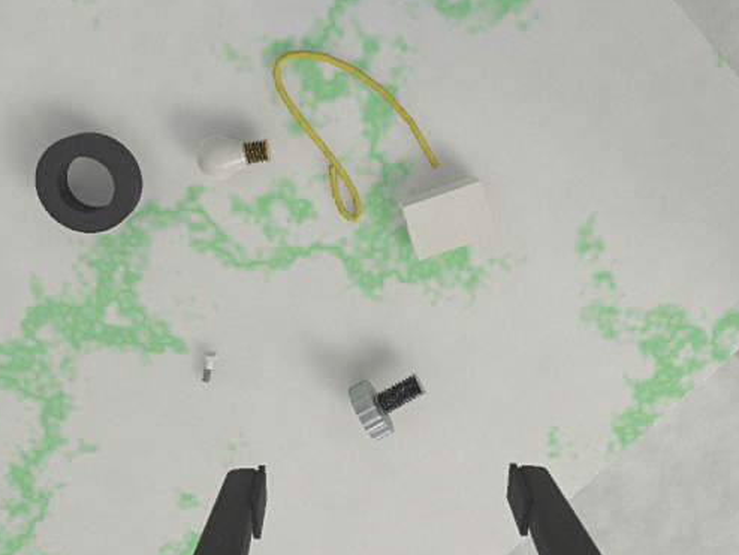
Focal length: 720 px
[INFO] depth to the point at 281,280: 45.5 cm.
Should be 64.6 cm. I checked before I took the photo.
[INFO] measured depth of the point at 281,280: 64.6 cm.
